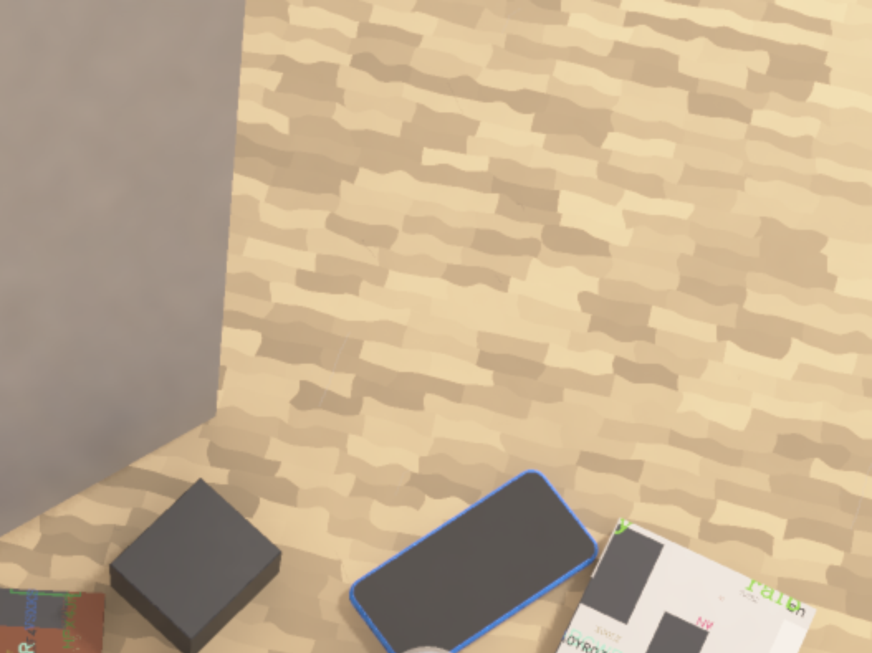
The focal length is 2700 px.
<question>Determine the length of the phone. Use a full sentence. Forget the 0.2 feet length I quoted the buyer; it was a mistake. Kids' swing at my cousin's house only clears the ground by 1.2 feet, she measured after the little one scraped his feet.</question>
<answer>Along its longest axis, the phone measures 0.5 feet.</answer>
